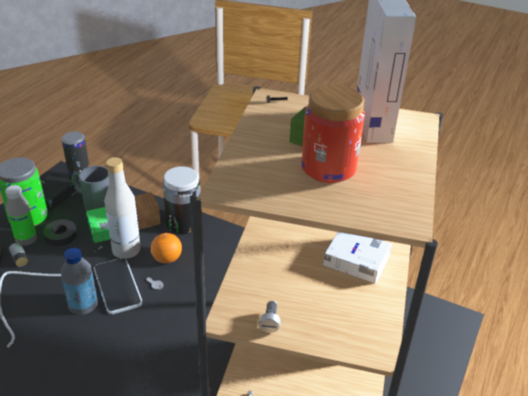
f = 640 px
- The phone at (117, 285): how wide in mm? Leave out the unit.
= 68
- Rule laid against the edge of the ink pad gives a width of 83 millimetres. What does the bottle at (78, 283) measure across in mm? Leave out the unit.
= 53
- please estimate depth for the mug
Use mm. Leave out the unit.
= 1433
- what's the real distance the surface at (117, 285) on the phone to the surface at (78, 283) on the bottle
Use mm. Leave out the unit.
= 115
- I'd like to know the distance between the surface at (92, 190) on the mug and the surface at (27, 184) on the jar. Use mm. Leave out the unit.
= 140
